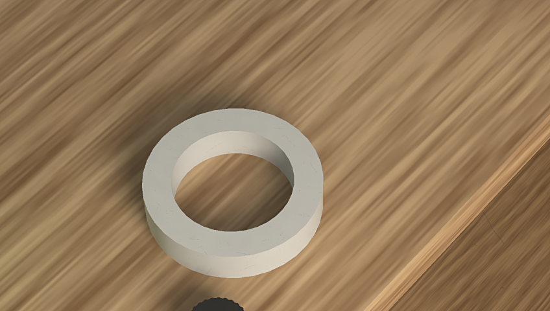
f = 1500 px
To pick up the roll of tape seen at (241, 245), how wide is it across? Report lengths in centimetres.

It's about 11 cm across.

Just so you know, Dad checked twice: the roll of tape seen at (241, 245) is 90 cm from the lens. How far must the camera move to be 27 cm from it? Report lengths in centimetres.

That comes to 63 cm.

